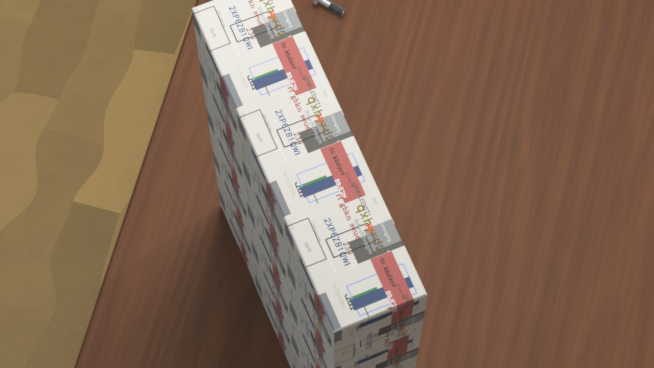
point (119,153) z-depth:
197.6 cm
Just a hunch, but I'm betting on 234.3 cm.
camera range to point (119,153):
197.6 cm
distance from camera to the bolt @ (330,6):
130.5 cm
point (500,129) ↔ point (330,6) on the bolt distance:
15 cm
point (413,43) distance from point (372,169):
10.1 cm
